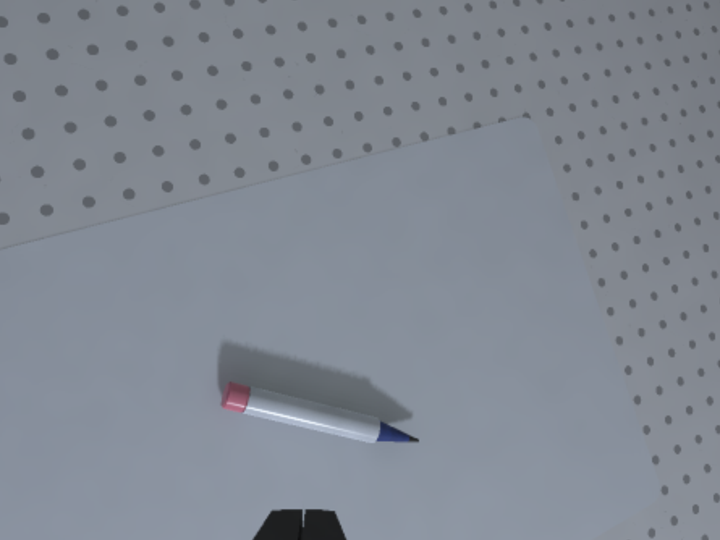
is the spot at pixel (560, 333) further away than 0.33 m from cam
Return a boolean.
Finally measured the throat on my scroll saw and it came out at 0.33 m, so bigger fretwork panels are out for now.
true
